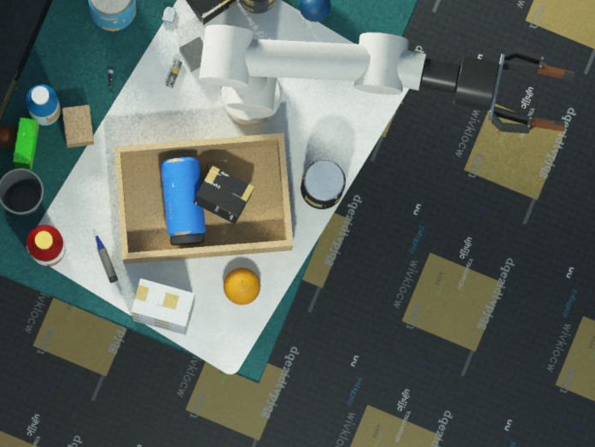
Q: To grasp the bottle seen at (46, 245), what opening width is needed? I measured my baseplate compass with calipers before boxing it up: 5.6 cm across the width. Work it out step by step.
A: Distance from the camera ≈ 503.9 cm
Opposite edges: (30, 253), (61, 237)
Size in pixels = sqrt((61 - 30)^2 + (253 - 237)^2) = 35 px
Focal length ≈ 2890 px
True size = distance from the camera * size in pixels / focal length = 503.9 * 35 / 2890 = 6.1 cm
